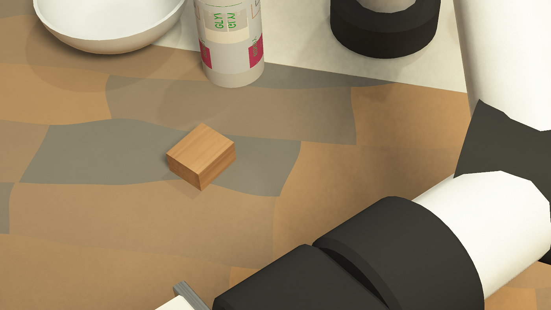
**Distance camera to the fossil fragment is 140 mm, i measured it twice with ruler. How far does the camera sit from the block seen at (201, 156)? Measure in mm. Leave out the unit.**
559

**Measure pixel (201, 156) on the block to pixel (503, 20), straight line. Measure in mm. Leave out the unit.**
261

